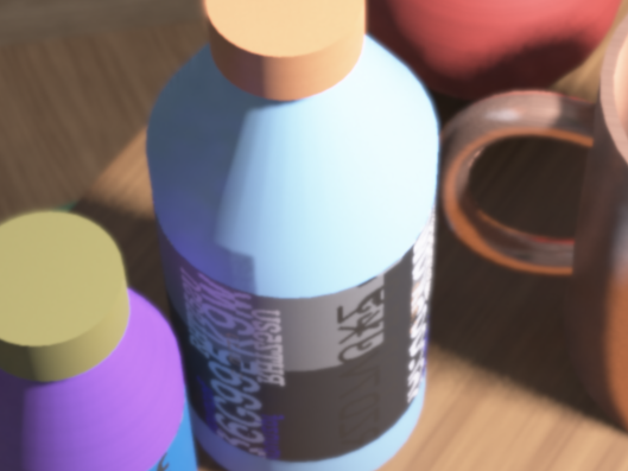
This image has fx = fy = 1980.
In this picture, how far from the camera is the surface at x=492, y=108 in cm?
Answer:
44
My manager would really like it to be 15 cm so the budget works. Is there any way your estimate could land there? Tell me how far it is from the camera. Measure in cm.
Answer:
44
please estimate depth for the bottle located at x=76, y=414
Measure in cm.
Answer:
38
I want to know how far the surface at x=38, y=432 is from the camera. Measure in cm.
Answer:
38
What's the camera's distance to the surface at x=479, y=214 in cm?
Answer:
48
